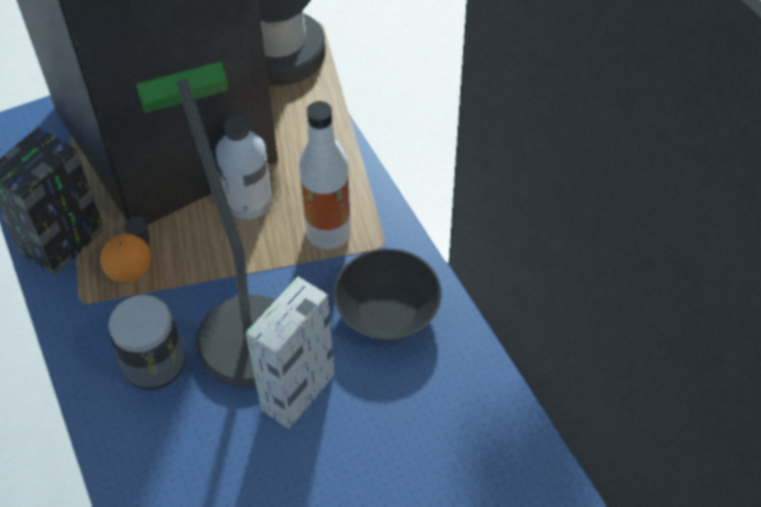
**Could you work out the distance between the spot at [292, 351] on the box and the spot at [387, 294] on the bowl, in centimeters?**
23.5 cm

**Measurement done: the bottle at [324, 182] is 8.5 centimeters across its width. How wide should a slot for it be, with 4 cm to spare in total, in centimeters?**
12.5 cm

